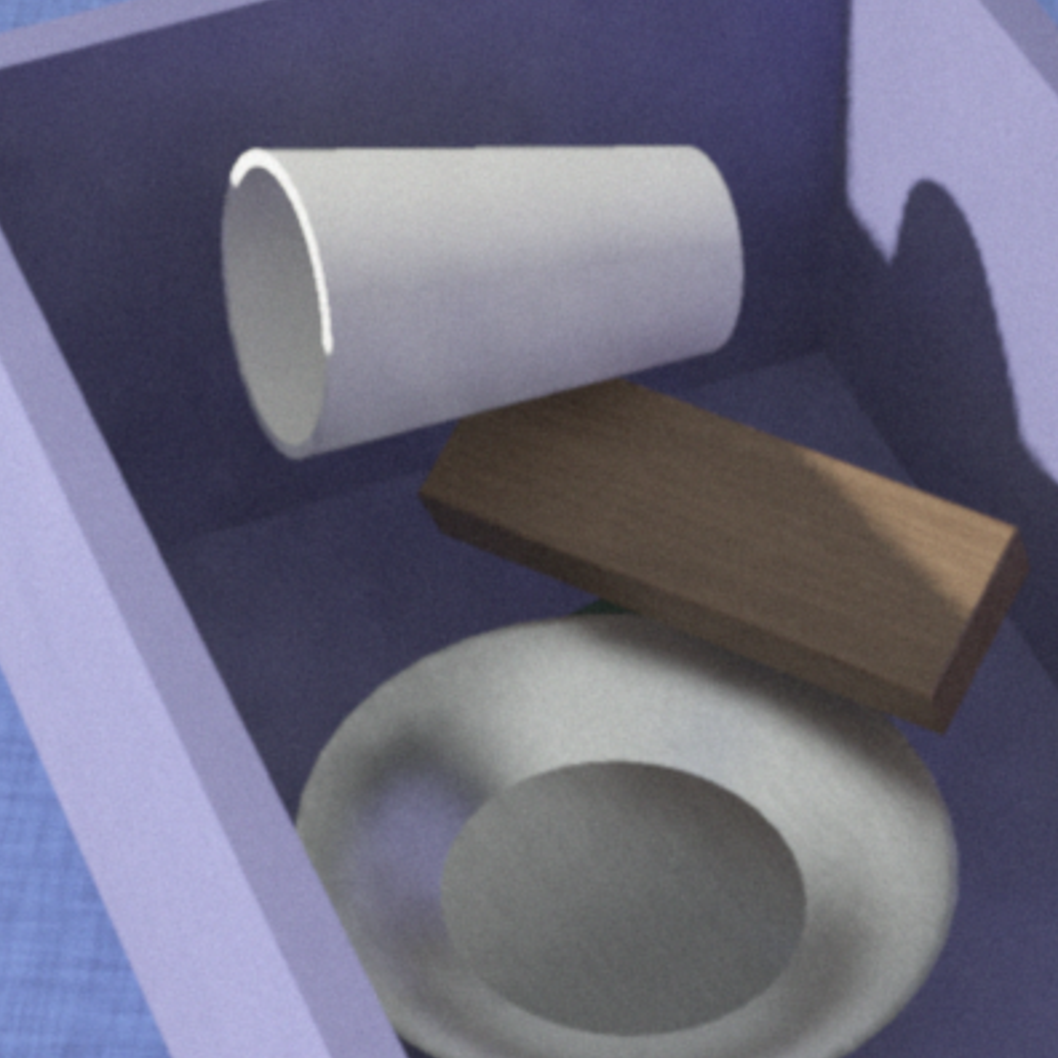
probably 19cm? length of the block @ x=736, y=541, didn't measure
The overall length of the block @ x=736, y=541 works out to 14.2cm.
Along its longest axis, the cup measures 12.3cm.
